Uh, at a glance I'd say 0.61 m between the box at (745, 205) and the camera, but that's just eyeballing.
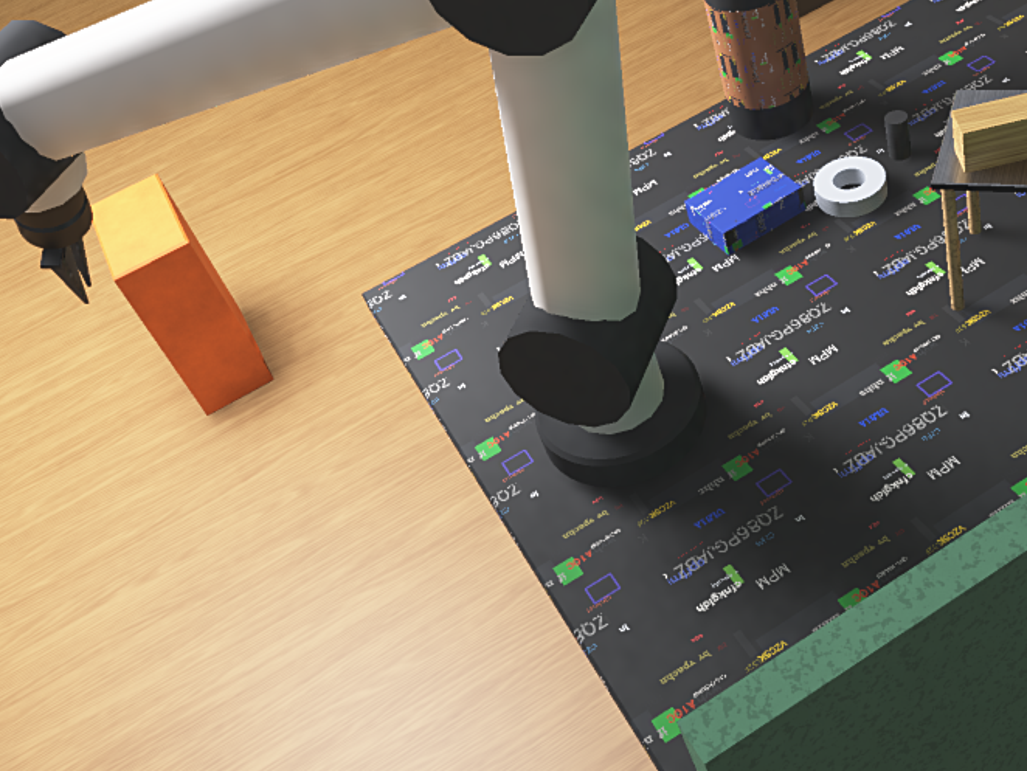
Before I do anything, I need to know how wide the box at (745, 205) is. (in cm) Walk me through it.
Depth: about 121.6 cm
Endpoints: (701, 231), (789, 178)
Apparent size = sqrt((789 - 701)^2 + (231 - 178)^2) = 103 px
Focal length: about 1280 px
Real size = depth * apparent size / focal length = 121.6 * 103 / 1280 = 9.8 cm
